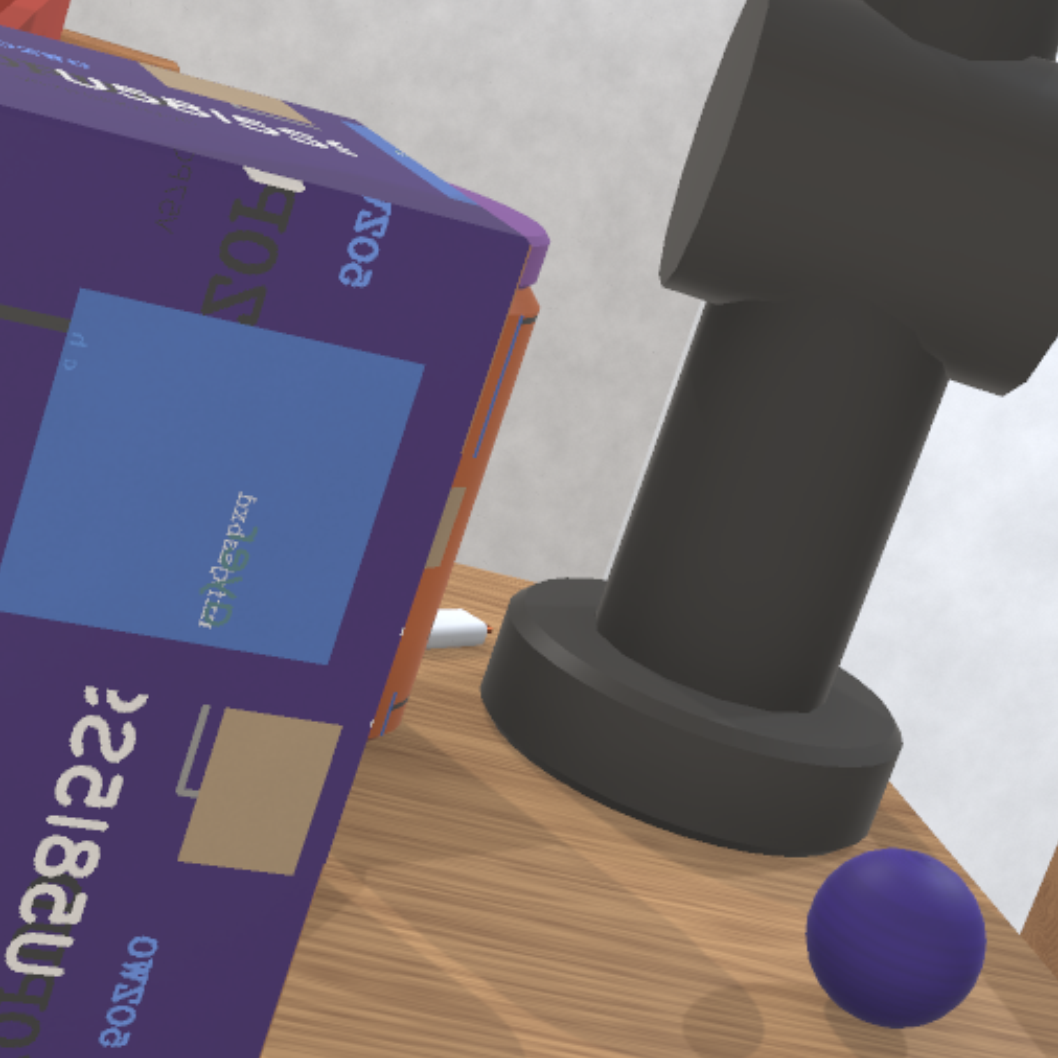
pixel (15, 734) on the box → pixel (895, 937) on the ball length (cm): 34
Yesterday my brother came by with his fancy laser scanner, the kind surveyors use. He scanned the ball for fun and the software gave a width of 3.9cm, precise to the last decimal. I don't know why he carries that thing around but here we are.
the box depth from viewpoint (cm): 28.1
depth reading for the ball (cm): 54.1
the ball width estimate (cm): 3.9
